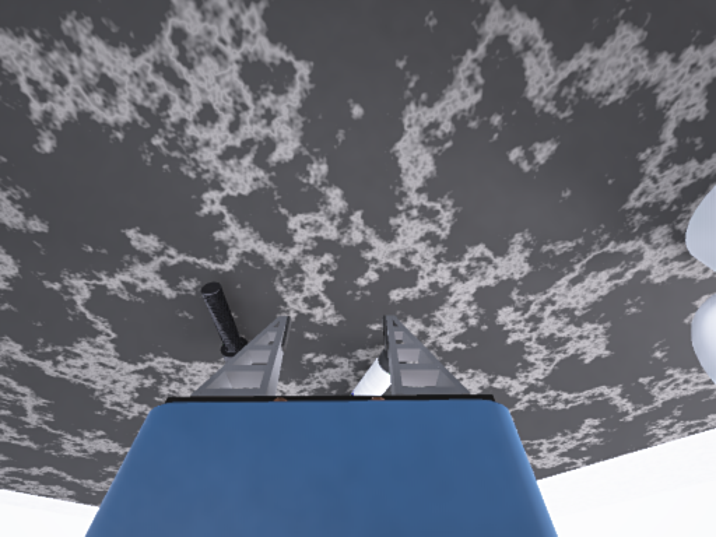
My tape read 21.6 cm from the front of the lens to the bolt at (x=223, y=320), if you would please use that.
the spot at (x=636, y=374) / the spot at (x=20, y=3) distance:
47.7 cm
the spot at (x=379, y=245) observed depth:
19.9 cm
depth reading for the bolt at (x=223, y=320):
21.6 cm
